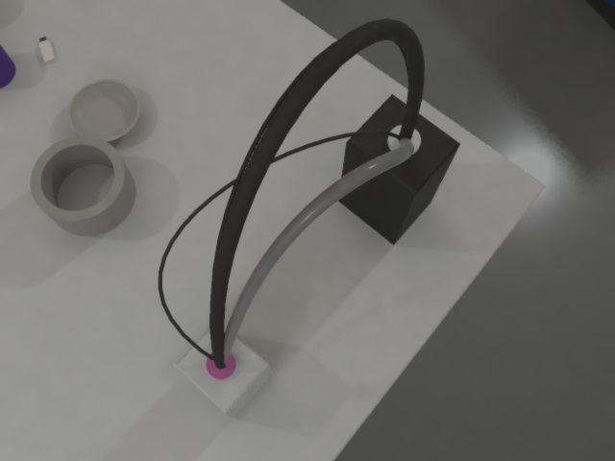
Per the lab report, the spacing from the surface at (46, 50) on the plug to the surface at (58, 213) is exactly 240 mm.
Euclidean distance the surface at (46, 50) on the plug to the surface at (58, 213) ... 240 mm
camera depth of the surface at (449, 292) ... 668 mm
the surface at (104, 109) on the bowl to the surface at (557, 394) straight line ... 1168 mm
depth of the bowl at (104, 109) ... 735 mm
